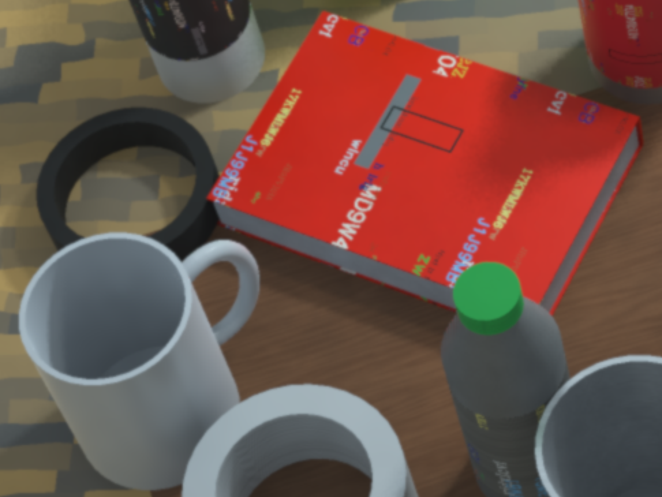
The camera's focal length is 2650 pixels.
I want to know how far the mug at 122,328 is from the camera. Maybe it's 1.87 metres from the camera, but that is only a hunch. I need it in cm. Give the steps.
Physical span ≈ 9.6 cm
Opposite edges: (27, 353), (227, 368)
Span in the image = sqrt((227 - 27)^2 + (368 - 353)^2) = 201 px
Depth = focal length * physical span / span in the image = 2650 * 9.6 / 201 = 126.6 cm
